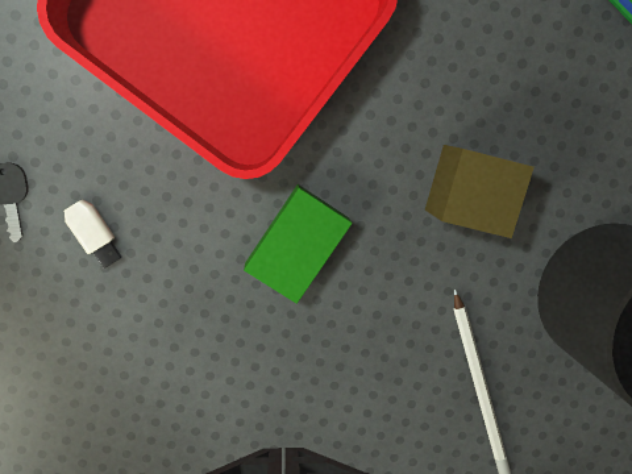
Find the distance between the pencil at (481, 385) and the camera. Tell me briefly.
I'd say 41.6 cm.

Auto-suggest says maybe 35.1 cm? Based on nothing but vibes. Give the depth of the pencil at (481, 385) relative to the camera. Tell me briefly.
Around 41.6 cm.

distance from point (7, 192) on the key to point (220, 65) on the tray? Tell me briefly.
It comes to 14.6 cm.

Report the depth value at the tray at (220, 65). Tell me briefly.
37.2 cm from the camera.

